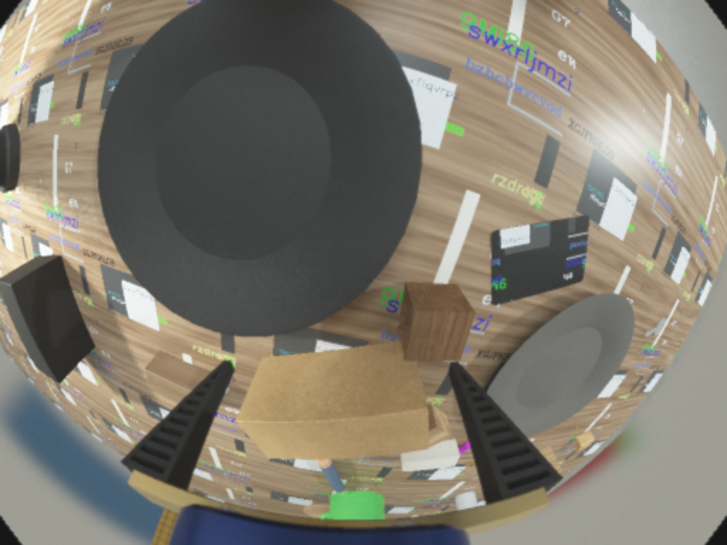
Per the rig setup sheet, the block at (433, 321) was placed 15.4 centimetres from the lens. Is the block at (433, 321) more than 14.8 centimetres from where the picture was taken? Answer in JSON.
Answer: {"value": true}
